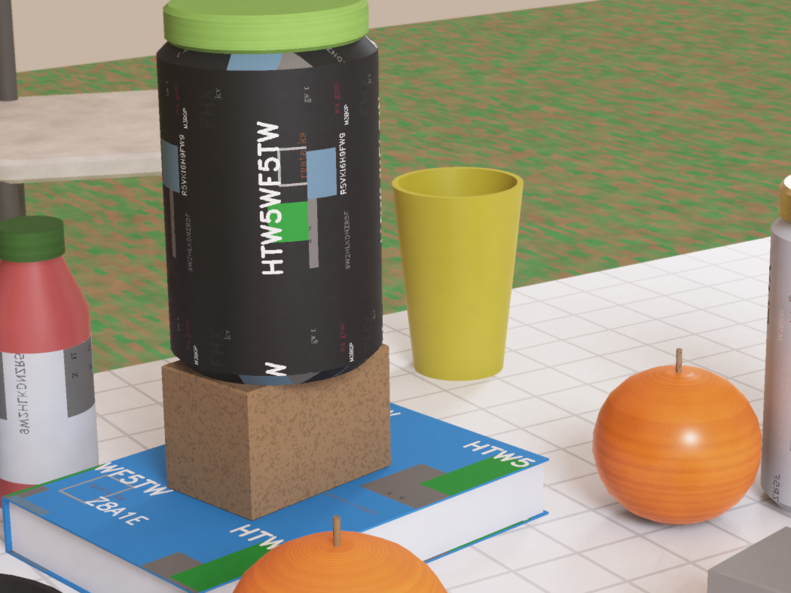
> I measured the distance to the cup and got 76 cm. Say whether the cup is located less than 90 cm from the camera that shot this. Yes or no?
yes
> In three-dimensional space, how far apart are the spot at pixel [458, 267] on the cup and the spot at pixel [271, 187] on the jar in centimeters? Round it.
about 20 cm
